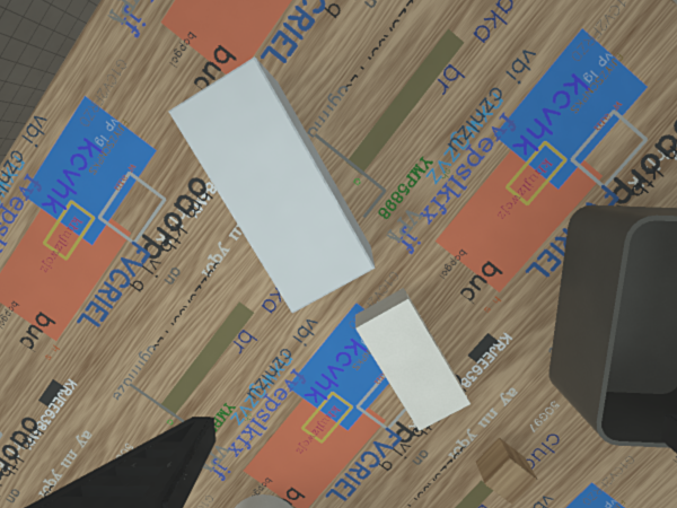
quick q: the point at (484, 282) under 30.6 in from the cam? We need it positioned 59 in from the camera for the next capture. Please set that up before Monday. Yes
